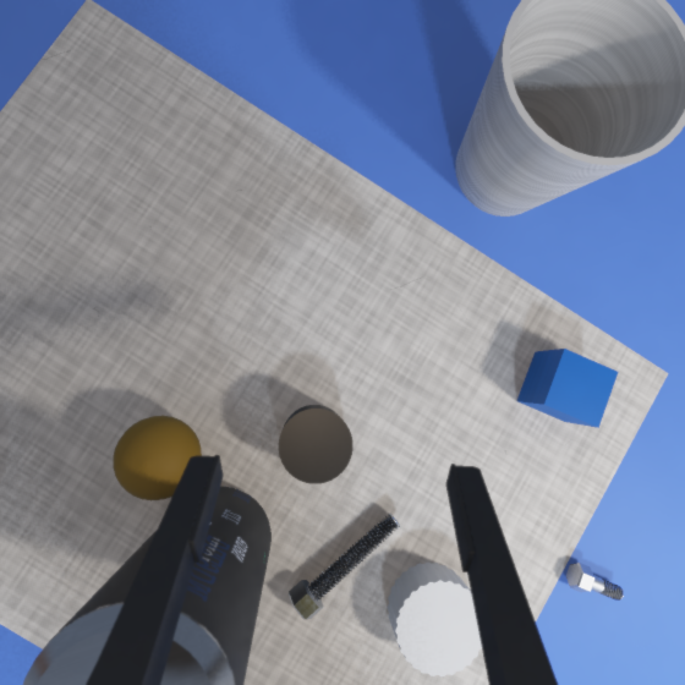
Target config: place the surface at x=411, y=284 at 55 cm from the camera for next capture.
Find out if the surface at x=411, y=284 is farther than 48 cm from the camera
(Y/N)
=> N
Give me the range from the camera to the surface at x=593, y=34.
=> The range from the camera to the surface at x=593, y=34 is 21 cm.
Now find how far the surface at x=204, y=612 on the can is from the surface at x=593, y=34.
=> Taking depth into account, the surface at x=204, y=612 on the can and the surface at x=593, y=34 are 27 cm apart.
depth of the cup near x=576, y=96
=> The cup near x=576, y=96 is at a depth of 24 cm.
